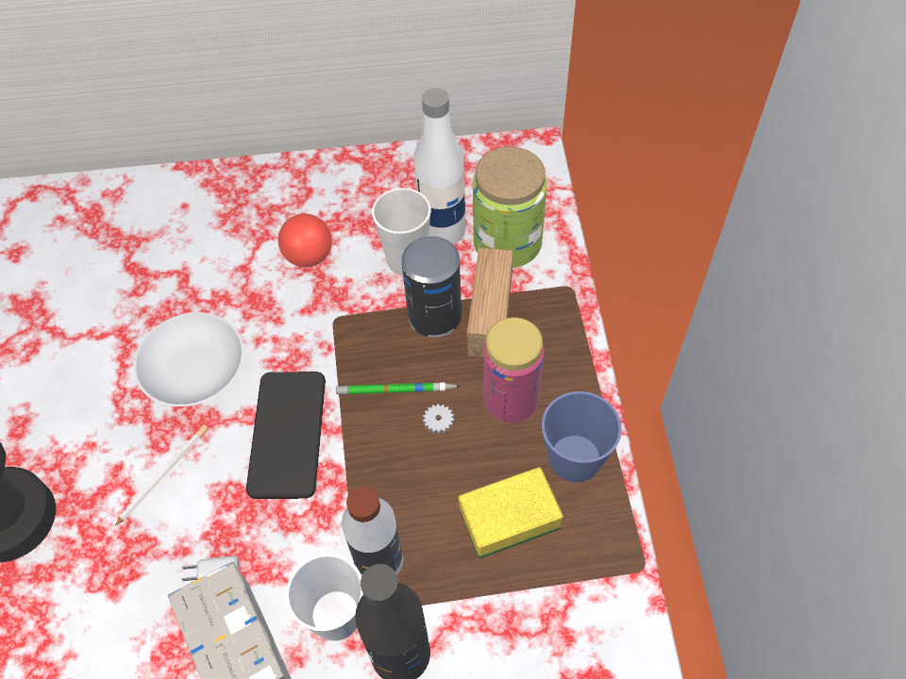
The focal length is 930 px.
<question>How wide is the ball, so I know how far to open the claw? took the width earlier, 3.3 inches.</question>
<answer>3.3 inches.</answer>
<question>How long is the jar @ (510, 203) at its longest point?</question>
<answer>6.2 inches.</answer>
